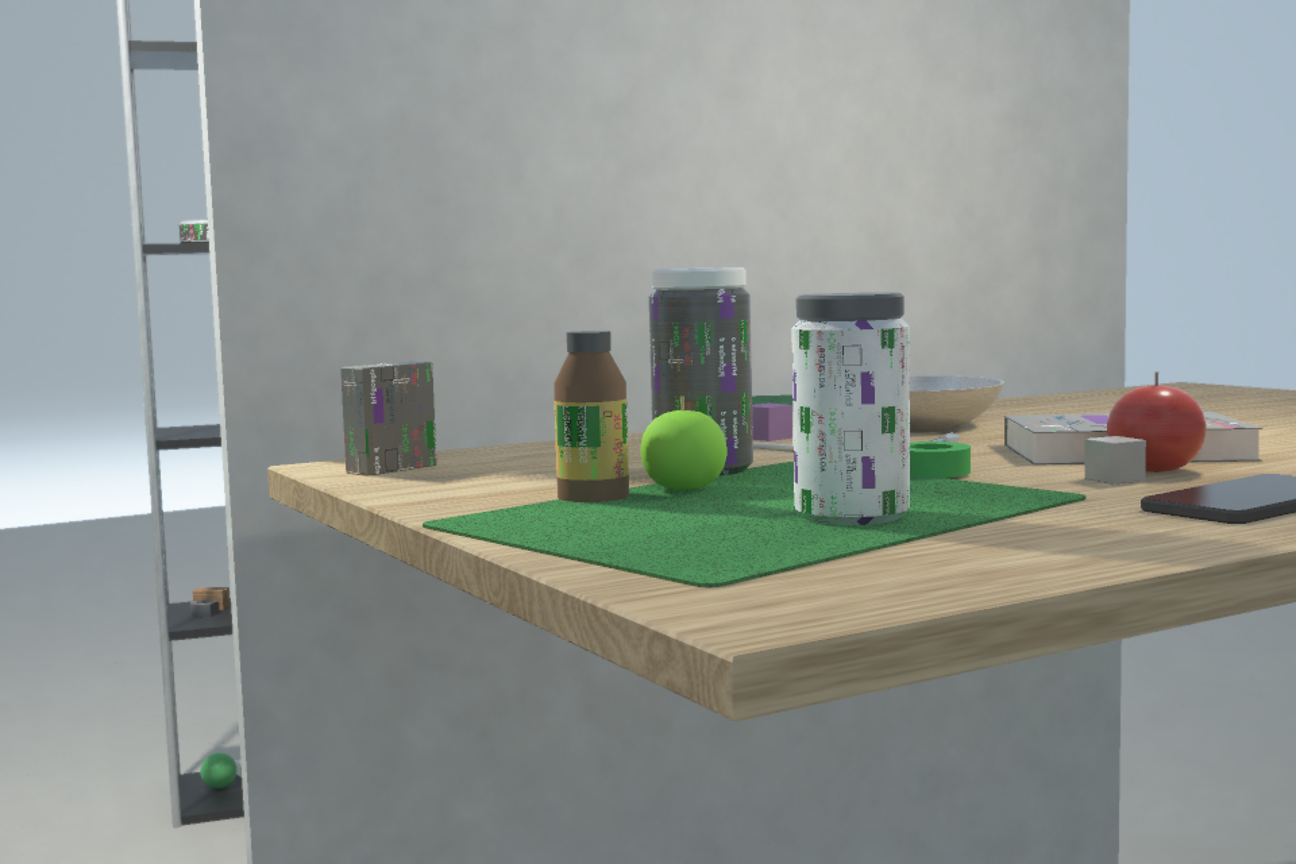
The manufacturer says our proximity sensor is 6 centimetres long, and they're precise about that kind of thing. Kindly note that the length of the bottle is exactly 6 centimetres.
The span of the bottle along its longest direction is 6 centimetres.
